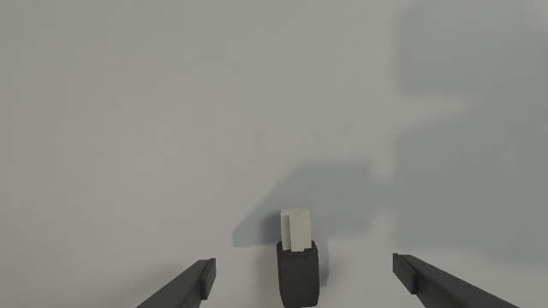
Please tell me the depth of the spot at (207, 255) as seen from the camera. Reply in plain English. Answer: It's 12.7 centimeters away.
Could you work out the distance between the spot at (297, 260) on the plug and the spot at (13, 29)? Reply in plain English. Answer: approx 14.4 centimeters
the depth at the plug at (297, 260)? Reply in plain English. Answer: Around 11.4 centimeters.
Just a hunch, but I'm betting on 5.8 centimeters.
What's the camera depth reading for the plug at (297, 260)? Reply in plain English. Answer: I'd estimate 11.4 centimeters.
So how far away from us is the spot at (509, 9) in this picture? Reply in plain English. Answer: Somewhere near 12 centimeters.
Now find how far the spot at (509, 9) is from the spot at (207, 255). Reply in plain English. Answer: About 16.3 centimeters apart.
